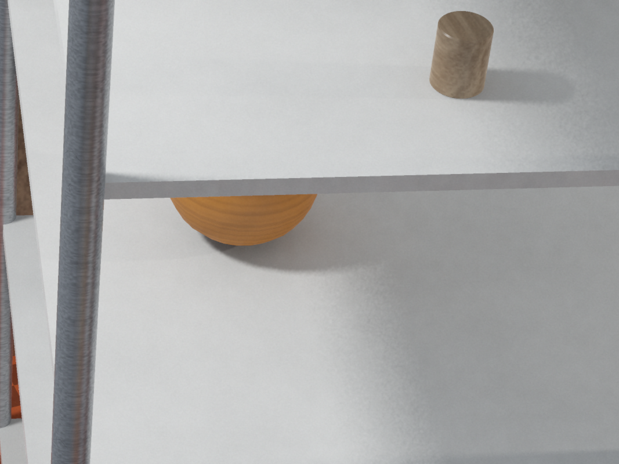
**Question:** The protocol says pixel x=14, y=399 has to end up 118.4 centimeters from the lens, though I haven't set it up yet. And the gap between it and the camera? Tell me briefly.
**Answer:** The camera is 125.5 centimeters from pixel x=14, y=399.

